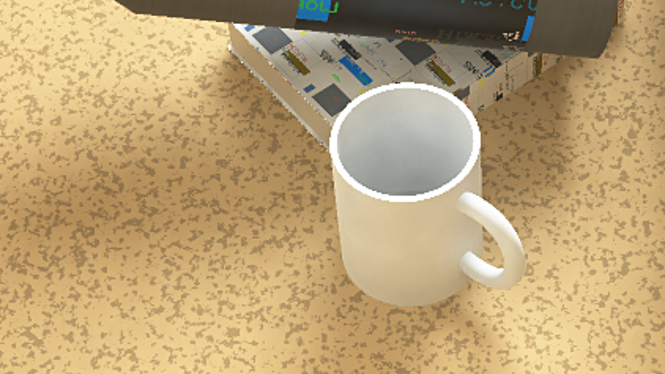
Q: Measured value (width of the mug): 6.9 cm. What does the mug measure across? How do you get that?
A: Actual size ≈ 6.9 cm (given)
So the width is 6.9 cm.
